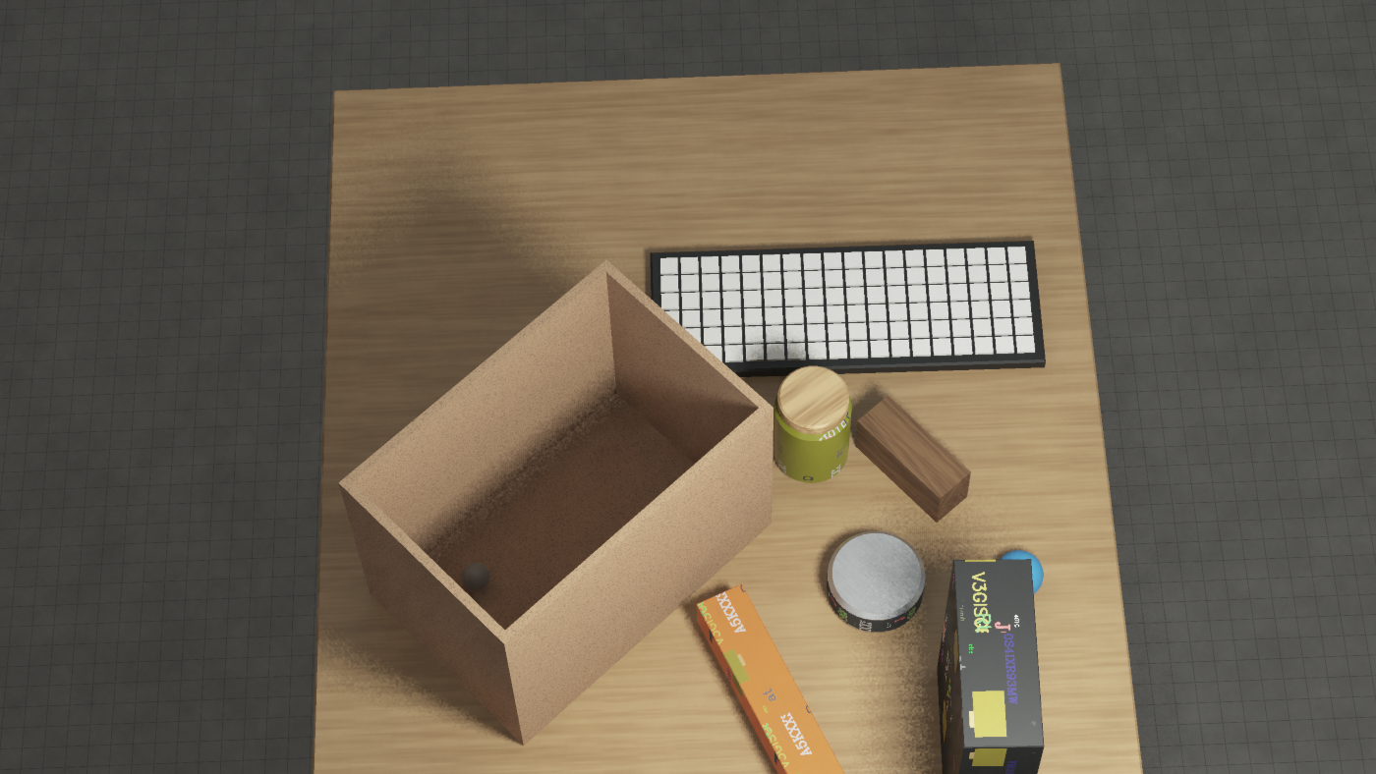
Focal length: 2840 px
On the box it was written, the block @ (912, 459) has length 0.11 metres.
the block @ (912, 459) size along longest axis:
0.11 metres.
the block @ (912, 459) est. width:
0.05 metres.
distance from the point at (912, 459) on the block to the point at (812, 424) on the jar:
0.1 metres.
